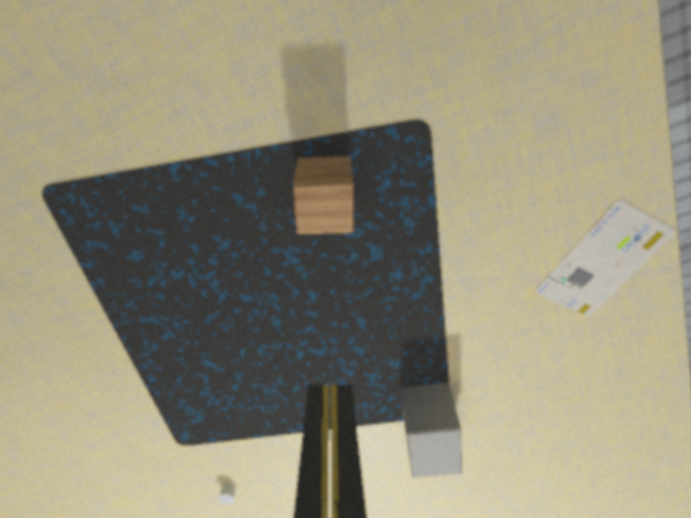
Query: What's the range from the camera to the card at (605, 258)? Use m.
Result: 0.35 meters
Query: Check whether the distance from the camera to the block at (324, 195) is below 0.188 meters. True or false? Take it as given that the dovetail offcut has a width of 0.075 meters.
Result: false
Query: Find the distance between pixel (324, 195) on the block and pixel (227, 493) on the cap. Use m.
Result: 0.357 meters
